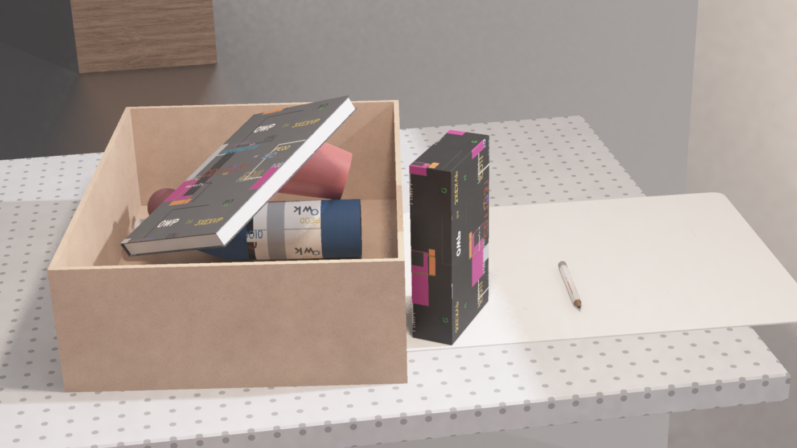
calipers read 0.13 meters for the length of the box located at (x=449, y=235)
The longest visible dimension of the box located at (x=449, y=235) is 0.13 meters.
